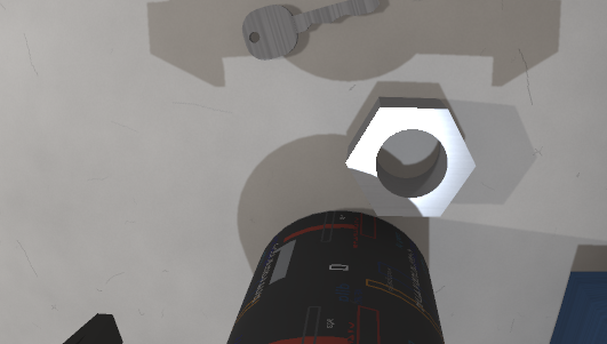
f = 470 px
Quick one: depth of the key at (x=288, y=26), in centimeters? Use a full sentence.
The z-distance from the camera to the key at (x=288, y=26) is 16.2 cm.
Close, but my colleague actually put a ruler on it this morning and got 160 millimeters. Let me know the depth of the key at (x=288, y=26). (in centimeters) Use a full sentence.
Measured from the camera, the key at (x=288, y=26) is 16 cm away.
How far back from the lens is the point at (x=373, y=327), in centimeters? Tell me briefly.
The depth of the point at (x=373, y=327) is 11.3 cm.
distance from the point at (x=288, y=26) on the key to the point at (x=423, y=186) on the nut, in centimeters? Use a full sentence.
Between the point at (x=288, y=26) on the key and the point at (x=423, y=186) on the nut, the distance is 7.4 cm.
